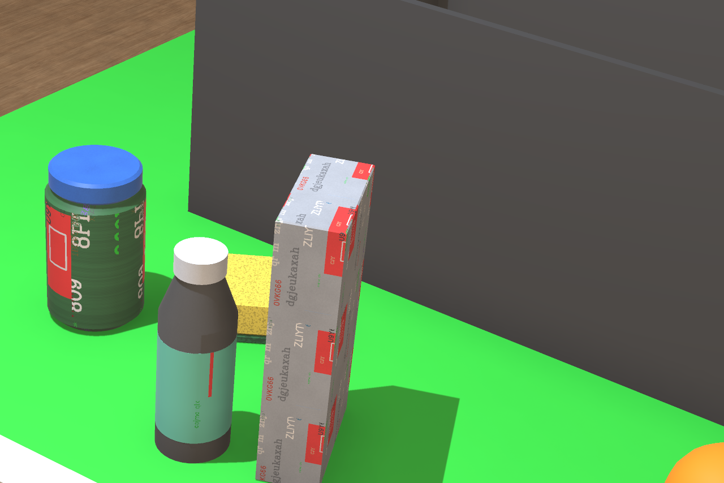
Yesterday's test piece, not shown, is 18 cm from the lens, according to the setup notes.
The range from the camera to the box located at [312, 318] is 69 cm.
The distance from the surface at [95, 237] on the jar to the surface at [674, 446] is 39 cm.
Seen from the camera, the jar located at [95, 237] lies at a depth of 83 cm.
